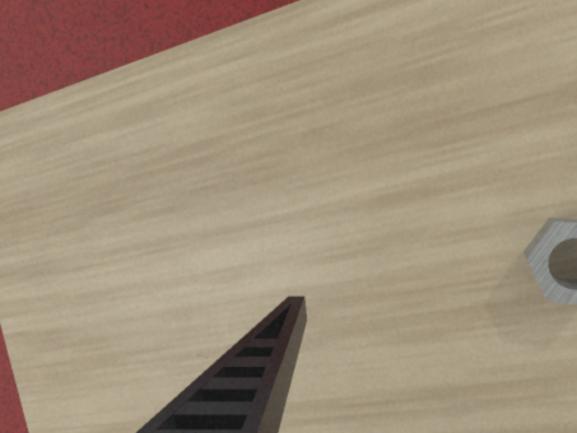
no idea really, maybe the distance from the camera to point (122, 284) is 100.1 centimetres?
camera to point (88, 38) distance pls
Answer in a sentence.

Point (88, 38) is at a depth of 26.6 centimetres.

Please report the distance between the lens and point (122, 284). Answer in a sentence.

In camera coordinates, point (122, 284) has a depth of 26.8 centimetres.

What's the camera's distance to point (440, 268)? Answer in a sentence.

The camera is separated from point (440, 268) by 18.3 centimetres.

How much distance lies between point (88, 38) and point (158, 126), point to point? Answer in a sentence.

As the crow flies, point (88, 38) to point (158, 126) is 6.7 centimetres.

